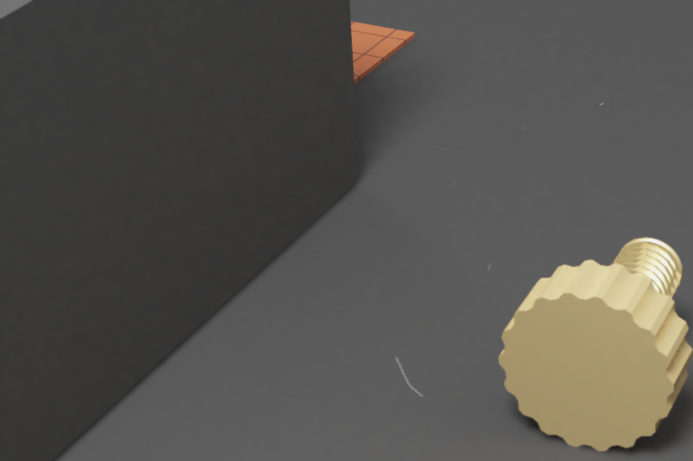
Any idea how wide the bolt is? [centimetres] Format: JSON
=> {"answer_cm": 4.9}
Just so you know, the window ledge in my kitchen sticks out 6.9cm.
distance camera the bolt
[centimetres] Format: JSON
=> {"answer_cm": 46.6}
